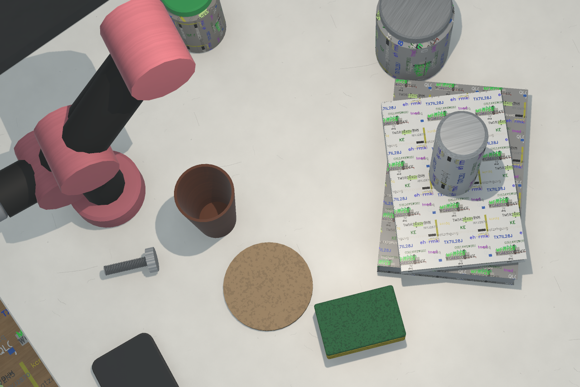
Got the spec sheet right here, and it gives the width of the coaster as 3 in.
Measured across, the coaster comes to 3 in.
